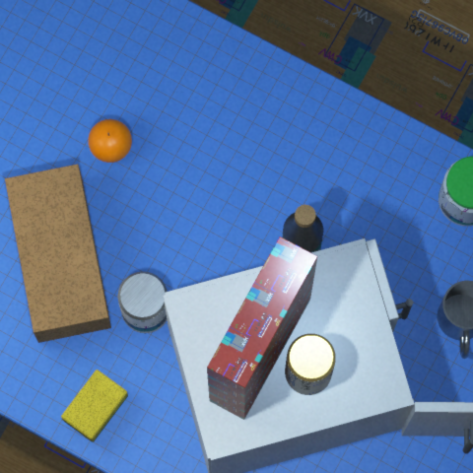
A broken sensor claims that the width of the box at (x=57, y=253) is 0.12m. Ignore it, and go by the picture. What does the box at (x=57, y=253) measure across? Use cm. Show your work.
Distance ≈ 313.4 cm
Opposite edges: (20, 260), (94, 246)
Apparent size = √((94 - 20)² + (260 - 246)²) = 75 px
Focal length ≈ 2090 px
Physical size = distance · apparent size / focal length = 313.4 · 75 / 2090 = 11.2 cm
